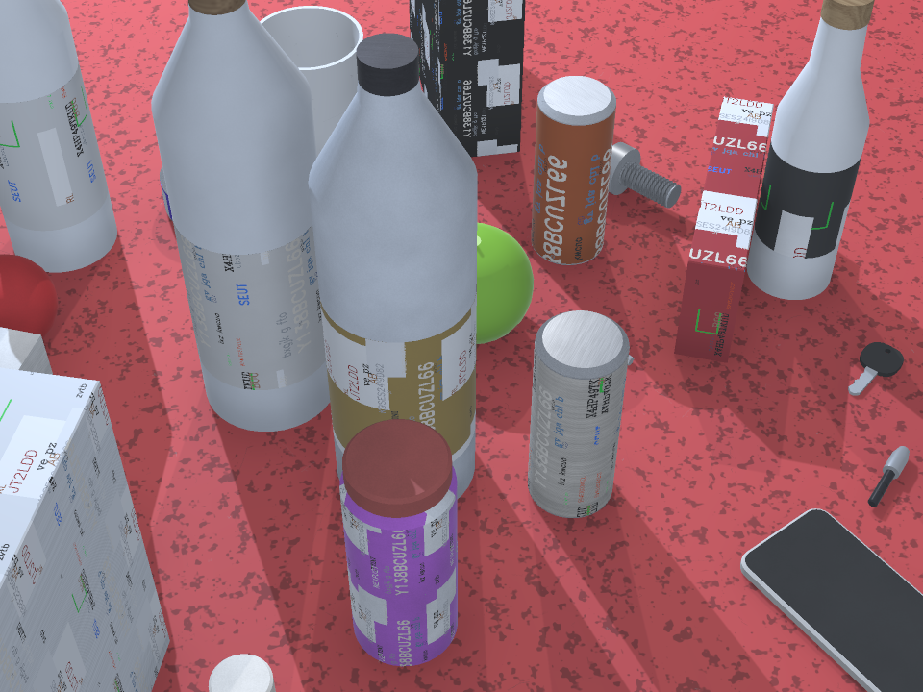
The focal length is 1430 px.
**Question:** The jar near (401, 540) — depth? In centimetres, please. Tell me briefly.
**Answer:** The depth is 71.6 centimetres.

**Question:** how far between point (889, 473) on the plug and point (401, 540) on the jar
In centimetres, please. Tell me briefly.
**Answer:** Close to 34.6 centimetres.

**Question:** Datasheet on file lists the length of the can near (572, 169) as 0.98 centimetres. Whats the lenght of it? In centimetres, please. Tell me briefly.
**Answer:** Roughly 13.8 centimetres. The 0.98 centimetres figure must have the wrong number or unit.

